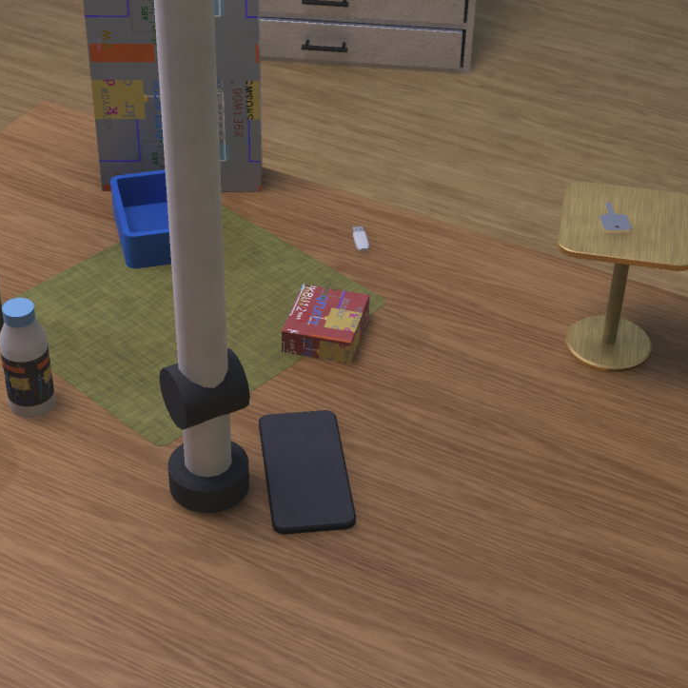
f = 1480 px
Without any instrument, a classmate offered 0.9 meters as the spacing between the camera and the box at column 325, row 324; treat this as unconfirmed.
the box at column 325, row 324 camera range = 1.5 meters
